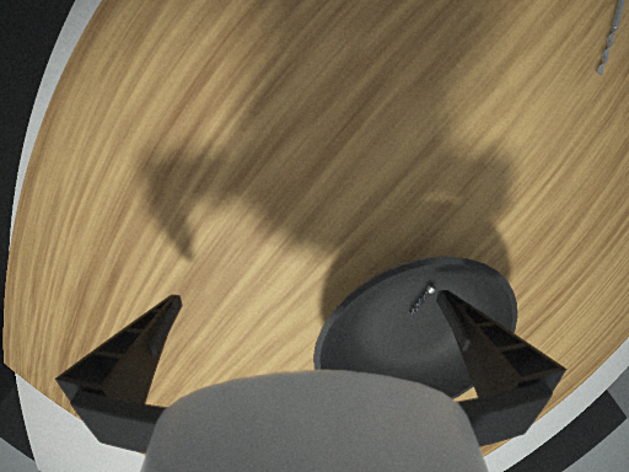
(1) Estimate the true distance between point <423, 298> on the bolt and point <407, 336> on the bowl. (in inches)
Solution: 1.1 in
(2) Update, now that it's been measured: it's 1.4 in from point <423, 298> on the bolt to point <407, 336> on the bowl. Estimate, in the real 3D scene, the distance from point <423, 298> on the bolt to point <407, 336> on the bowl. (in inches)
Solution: 1.4 in
